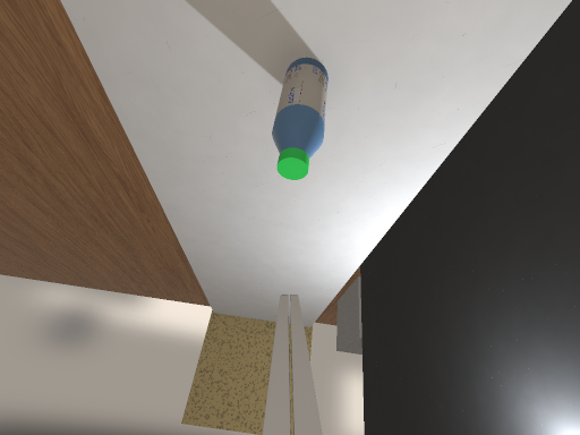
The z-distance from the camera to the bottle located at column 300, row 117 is 26.3 cm.
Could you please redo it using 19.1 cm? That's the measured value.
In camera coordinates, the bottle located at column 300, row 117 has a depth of 19.1 cm.
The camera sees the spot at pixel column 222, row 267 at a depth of 65.5 cm.
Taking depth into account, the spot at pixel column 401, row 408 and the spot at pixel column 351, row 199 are 62.9 cm apart.
